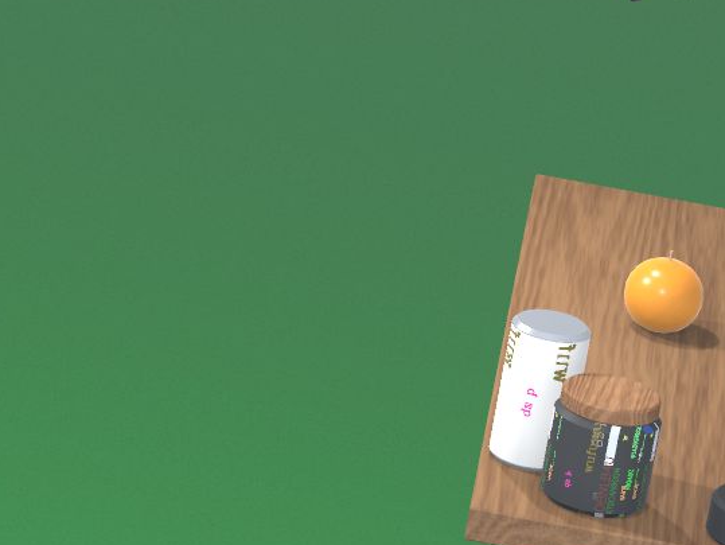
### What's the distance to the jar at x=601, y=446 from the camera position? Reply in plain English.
Around 13.2 ft.

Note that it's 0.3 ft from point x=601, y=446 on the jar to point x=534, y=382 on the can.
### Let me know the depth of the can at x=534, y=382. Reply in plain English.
Depth: 12.2 ft.

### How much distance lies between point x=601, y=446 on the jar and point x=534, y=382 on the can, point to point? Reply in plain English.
The answer is 0.3 ft.

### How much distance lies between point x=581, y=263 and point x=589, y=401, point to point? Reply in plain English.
Straight line: 1.9 ft.

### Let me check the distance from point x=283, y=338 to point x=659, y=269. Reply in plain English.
5.8 ft

